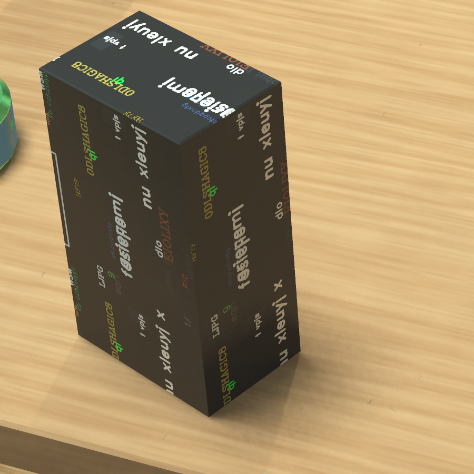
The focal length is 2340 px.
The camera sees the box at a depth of 1.03 m.
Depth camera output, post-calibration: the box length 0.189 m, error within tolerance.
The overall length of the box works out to 0.189 m.
